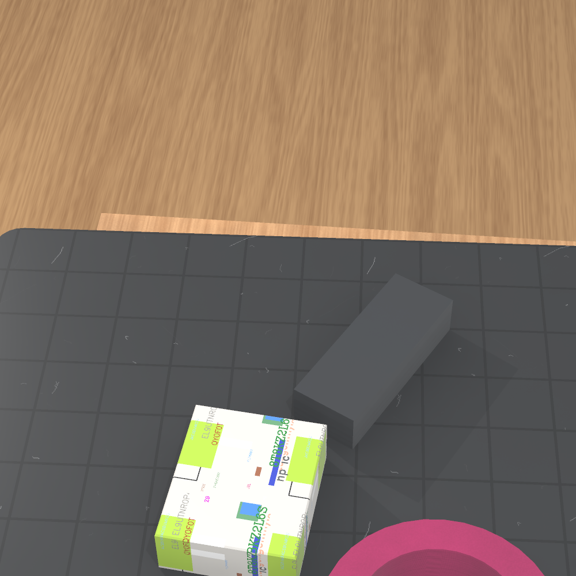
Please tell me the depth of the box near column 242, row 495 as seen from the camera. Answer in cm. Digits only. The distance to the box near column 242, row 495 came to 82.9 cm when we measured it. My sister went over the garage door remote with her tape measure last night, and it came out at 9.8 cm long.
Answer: 82.9
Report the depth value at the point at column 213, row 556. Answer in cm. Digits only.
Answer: 81.4
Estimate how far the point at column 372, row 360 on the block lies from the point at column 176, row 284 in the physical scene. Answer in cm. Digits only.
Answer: 17.1
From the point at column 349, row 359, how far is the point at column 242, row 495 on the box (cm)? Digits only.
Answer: 13
